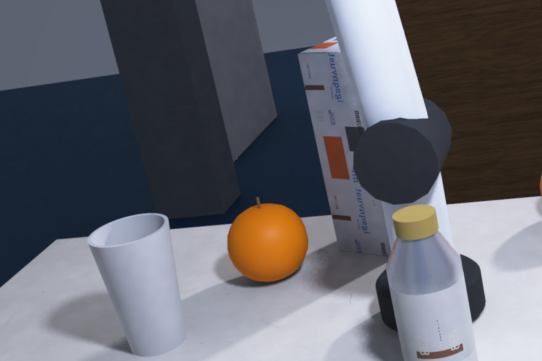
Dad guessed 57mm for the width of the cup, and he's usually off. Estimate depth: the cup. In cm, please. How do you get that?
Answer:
Real size ≈ 5.5 cm
Opposite edges: (111, 298), (176, 272)
Apparent size = √((176 - 111)² + (298 - 272)²) = 70 px
Focal length ≈ 1000 px
Depth = focal length · real size / apparent size = 1000 · 5.5 / 70 = 78.6 cm
